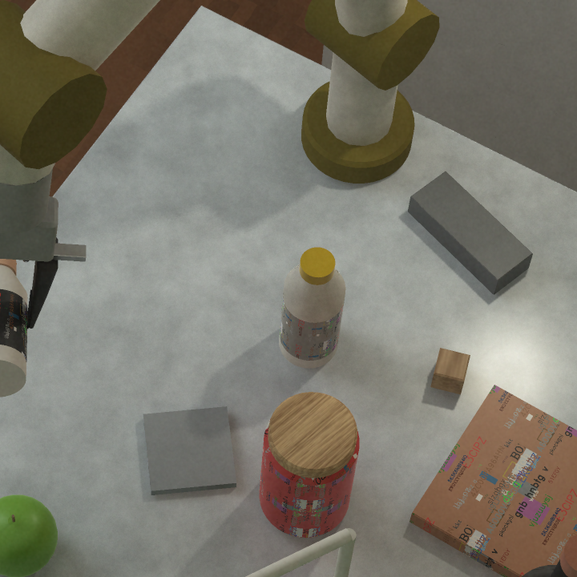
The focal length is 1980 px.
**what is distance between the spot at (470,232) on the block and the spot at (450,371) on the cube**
Roughly 0.15 meters.

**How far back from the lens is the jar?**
I'd say 1.59 meters.

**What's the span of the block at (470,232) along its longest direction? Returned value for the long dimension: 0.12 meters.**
0.12 meters.

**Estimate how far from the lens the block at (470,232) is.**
The depth is 1.79 meters.

